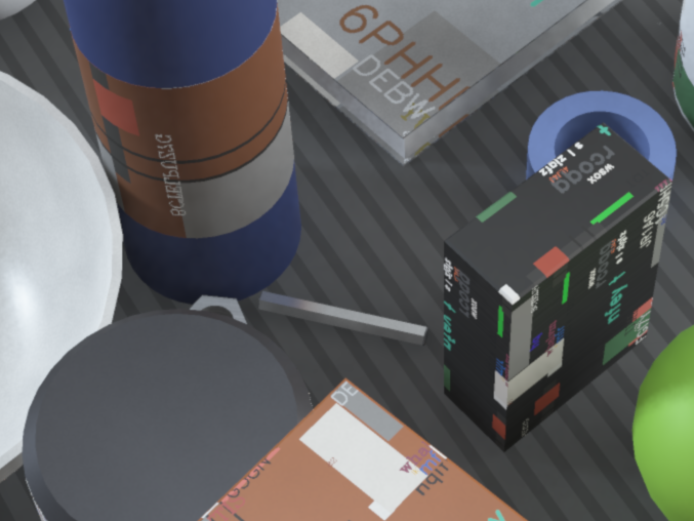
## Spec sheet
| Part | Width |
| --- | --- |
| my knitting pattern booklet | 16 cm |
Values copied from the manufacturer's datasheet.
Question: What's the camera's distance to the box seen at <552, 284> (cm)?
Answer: 54 cm.

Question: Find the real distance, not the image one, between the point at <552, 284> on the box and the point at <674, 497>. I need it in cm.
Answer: 7.1 cm.

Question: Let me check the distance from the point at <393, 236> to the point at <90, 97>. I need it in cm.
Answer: 12.8 cm.

